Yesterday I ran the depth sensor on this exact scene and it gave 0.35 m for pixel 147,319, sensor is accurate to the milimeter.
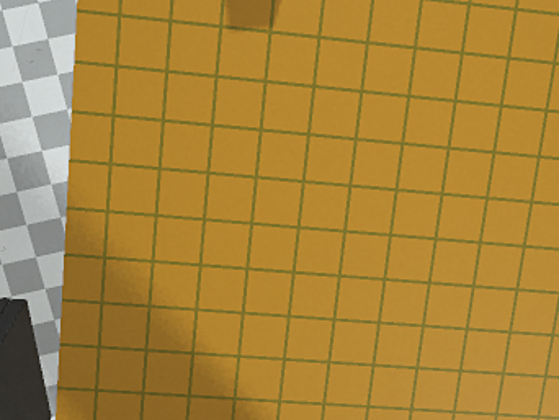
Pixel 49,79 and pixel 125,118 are 0.04 m apart.
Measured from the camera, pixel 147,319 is 0.35 m away.
